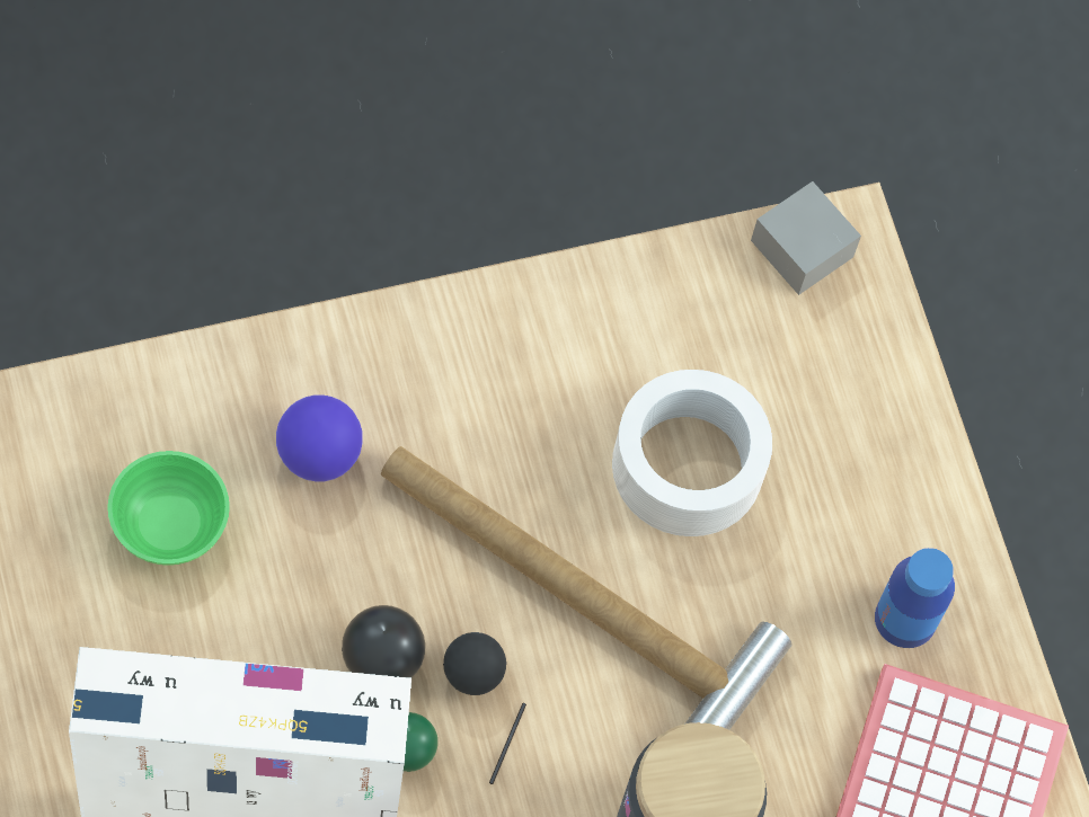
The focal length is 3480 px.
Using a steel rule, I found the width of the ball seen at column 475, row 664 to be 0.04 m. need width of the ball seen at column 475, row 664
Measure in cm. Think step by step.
Physical size ≈ 4.0 cm, as given
No estimate is needed, so the answer is 4.0 cm.
